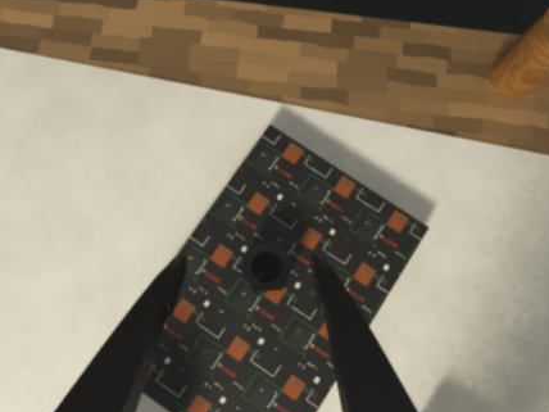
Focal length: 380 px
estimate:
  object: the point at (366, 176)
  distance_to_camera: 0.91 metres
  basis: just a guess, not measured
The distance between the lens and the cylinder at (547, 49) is 0.308 metres.
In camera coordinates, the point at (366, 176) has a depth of 0.357 metres.
